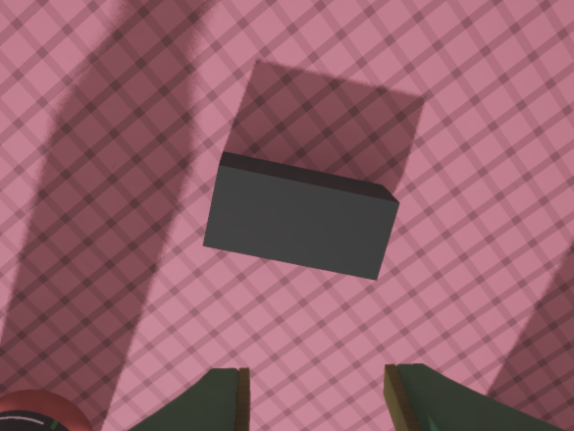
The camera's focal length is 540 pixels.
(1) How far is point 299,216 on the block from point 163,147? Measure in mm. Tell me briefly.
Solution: The 3D distance between point 299,216 on the block and point 163,147 comes to 64 mm.
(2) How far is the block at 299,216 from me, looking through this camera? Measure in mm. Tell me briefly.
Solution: The distance between the lens and the block at 299,216 is 200 mm.
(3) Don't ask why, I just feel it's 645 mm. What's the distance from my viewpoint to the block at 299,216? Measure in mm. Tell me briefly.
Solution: The z-distance from the camera to the block at 299,216 is 200 mm.
